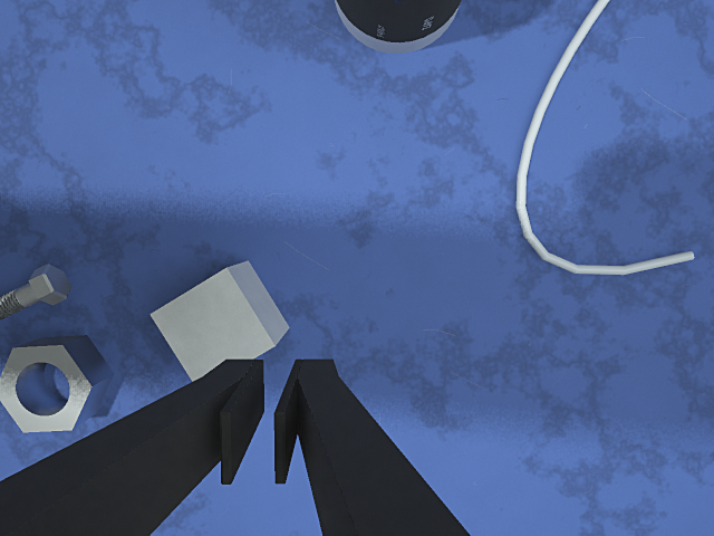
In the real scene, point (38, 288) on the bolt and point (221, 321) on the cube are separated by 9.1 cm, point to point.
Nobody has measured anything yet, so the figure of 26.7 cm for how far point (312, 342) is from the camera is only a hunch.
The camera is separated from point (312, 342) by 24.8 cm.
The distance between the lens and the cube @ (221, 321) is 21.1 cm.
